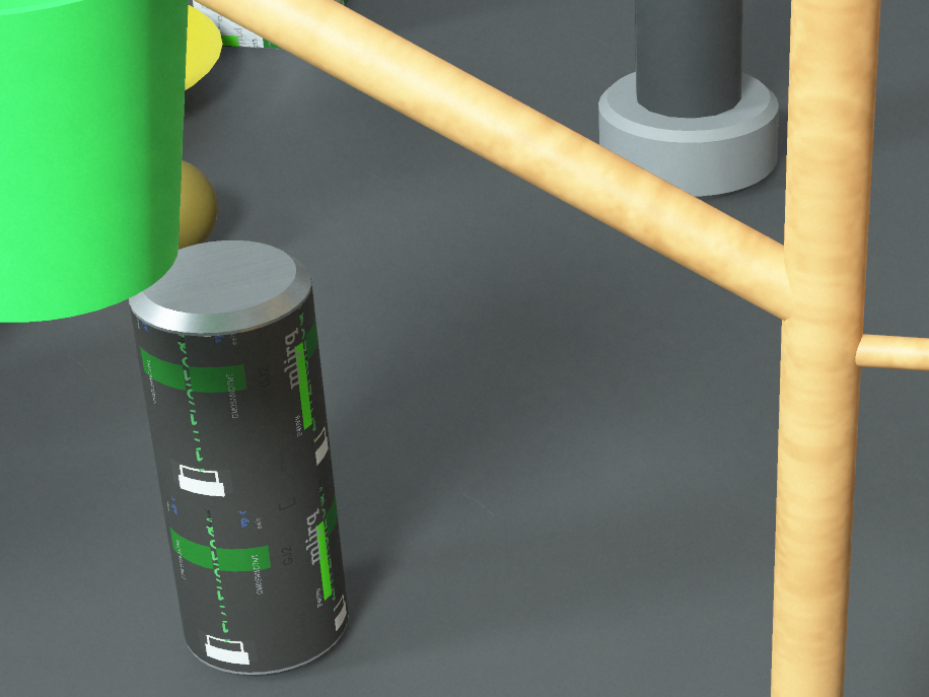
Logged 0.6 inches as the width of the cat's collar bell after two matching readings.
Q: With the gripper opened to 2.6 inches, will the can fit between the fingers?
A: yes
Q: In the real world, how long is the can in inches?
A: 5.5 inches
